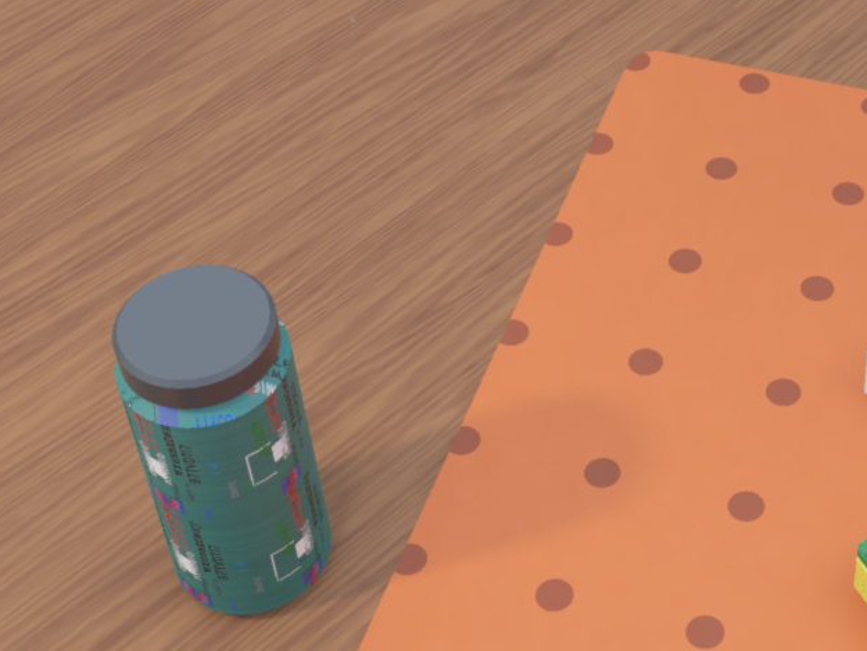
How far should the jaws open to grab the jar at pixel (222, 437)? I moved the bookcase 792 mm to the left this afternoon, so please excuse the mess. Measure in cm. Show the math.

Depth ≈ 73.4 cm
Edge pixels: (141, 464), (306, 414)
Apparent size = √((306 - 141)² + (464 - 414)²) = 172 px
Focal length ≈ 2090 px
Actual size = depth × apparent size / focal length = 73.4 × 172 / 2090 = 6.0 cm
